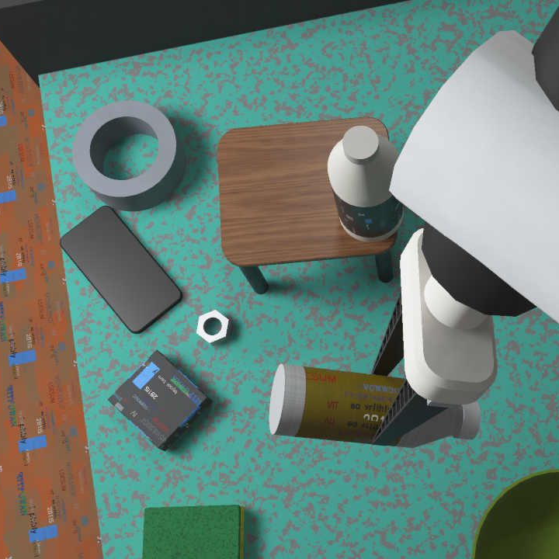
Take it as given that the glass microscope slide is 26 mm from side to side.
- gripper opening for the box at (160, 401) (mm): 82
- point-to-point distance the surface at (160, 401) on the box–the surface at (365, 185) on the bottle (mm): 361
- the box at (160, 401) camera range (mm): 1041
